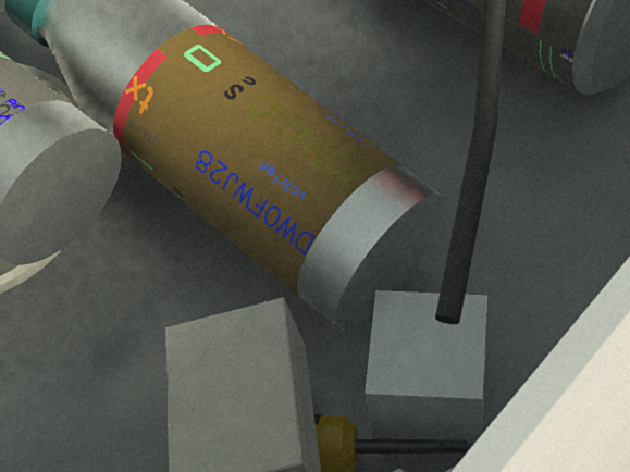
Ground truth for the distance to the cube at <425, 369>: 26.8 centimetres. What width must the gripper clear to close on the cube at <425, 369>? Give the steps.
Depth = 26.8 cm (as stated)
Edges: (368, 364), (484, 369)
Apparent size = √((484 - 368)² + (369 - 364)²) = 116 px
Focal length ≈ 1140 px
Actual size = depth · apparent size / focal length = 26.8 · 116 / 1140 = 2.7 cm
